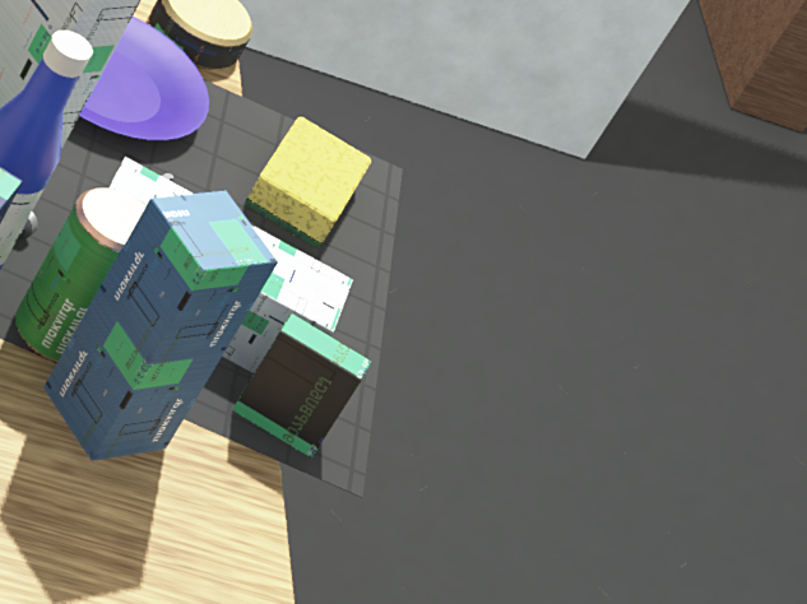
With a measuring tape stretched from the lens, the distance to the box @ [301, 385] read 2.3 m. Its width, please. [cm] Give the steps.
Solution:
Distance = 230.0 cm (given)
Opposite edges: (262, 362), (341, 410)
Size in the image = sqrt((341 - 262)^2 + (410 - 362)^2) = 92 px
Focal length: about 3170 px
True size = distance * size in the image / focal length = 230.0 * 92 / 3170 = 6.7 cm
